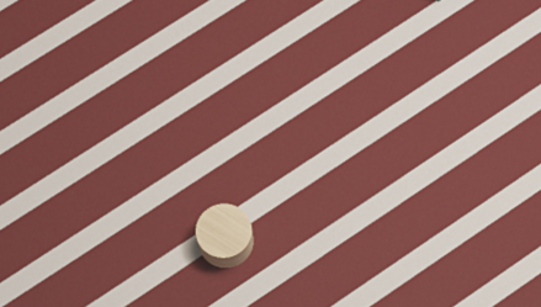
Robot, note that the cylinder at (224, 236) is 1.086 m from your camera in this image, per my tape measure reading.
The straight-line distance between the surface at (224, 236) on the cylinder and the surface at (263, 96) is 0.131 m.
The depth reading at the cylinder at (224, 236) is 1.086 m.
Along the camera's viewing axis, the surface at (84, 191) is 1.133 m out.
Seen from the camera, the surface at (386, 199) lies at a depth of 1.123 m.
